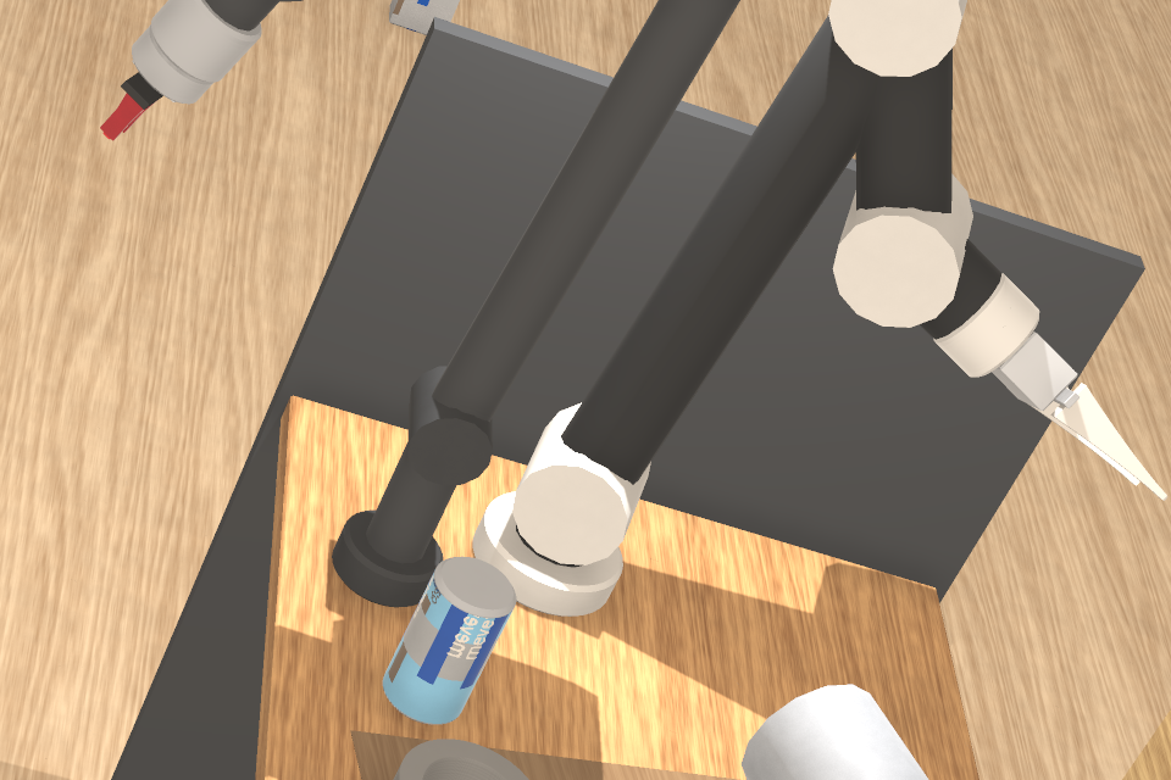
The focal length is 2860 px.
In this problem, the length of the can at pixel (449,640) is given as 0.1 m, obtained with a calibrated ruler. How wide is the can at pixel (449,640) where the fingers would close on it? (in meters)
0.05
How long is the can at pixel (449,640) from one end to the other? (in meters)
0.1
